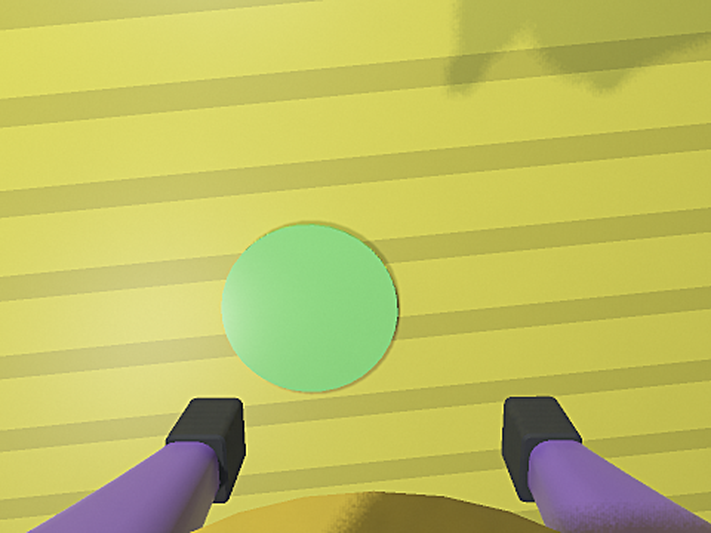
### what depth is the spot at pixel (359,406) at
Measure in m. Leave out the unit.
0.296

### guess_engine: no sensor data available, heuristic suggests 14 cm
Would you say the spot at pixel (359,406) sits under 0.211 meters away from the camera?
nope

